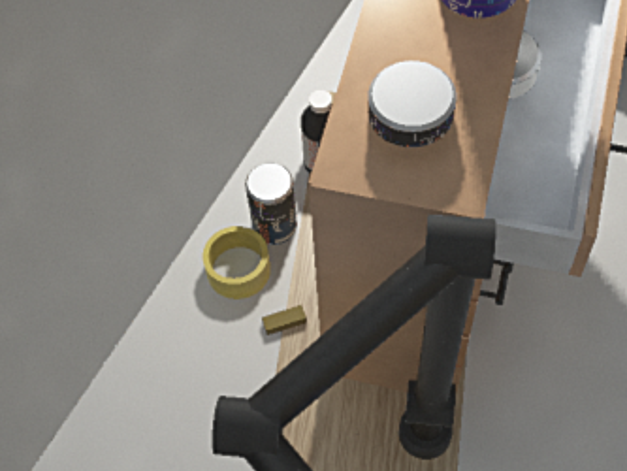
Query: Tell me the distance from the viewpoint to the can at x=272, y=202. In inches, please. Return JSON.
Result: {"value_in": 56}
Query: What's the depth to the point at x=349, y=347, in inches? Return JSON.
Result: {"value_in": 35.2}
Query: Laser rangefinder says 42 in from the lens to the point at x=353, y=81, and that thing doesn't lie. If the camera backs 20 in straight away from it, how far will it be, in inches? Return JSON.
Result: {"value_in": 62}
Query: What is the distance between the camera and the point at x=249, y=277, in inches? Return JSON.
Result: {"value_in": 56.4}
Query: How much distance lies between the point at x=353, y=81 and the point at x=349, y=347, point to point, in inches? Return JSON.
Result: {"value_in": 12.1}
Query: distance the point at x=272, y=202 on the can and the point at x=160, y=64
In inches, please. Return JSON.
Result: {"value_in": 60.6}
